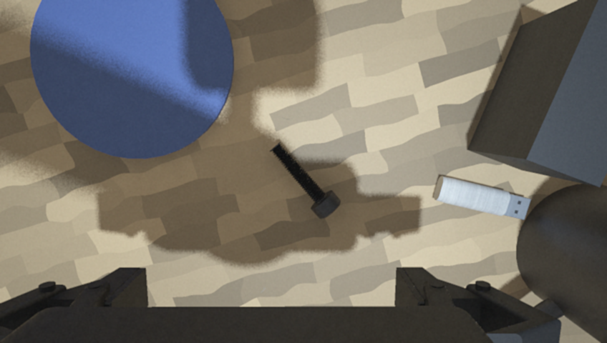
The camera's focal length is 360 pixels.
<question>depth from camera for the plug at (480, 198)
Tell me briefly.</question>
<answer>Roughly 19.1 cm.</answer>
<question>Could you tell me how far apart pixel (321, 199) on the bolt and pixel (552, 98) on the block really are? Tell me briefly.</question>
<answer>That's roughly 11 cm.</answer>
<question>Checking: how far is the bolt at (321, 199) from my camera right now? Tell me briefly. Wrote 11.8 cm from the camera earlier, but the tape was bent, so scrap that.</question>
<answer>Somewhere near 18.9 cm.</answer>
